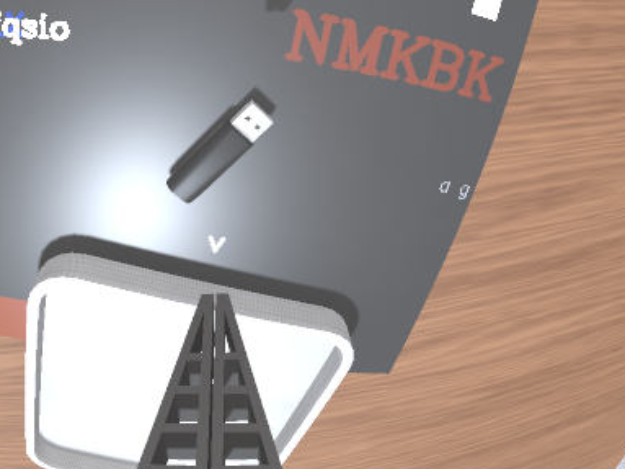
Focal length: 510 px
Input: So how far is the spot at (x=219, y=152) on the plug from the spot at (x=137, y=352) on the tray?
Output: 130 mm
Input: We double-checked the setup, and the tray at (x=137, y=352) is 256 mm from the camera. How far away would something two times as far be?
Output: 512 mm
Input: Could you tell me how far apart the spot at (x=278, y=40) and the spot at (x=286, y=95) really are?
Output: 23 mm
